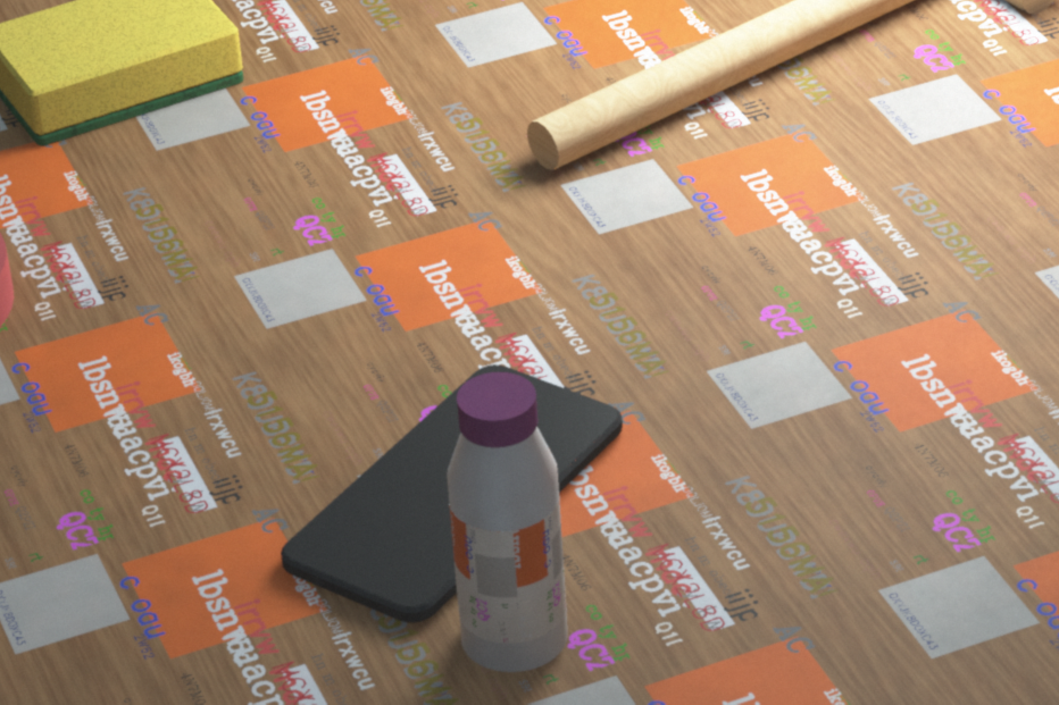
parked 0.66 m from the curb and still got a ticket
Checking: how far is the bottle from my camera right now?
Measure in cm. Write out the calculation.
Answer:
Real size ~ 4.2 cm
Edge pixels: (451, 526), (559, 517)
Size in the image = sqrt((559 - 451)**2 + (526 - 517)**2) = 108 px
Focal length ~ 3470 px
Depth = focal length * real size / size in the image = 3470 * 4.2 / 108 = 134.9 cm
